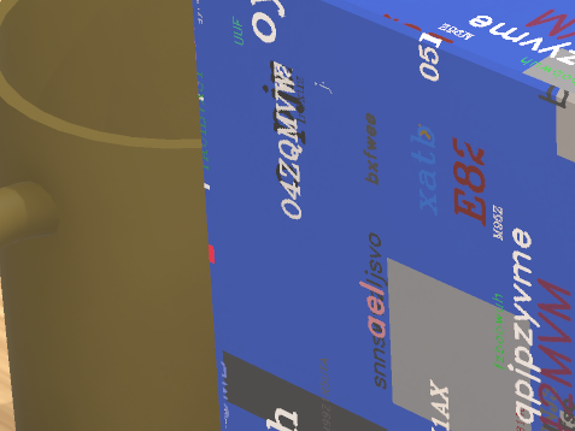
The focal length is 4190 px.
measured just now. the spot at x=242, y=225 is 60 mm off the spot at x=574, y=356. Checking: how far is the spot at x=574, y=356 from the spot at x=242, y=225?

60 mm

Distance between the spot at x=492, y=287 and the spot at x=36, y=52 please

around 260 mm

